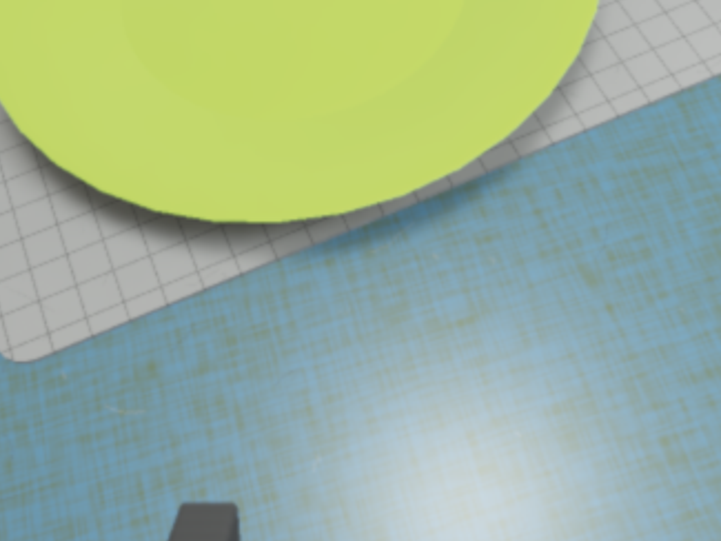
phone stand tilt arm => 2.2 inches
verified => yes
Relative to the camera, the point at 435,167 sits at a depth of 14.1 inches.
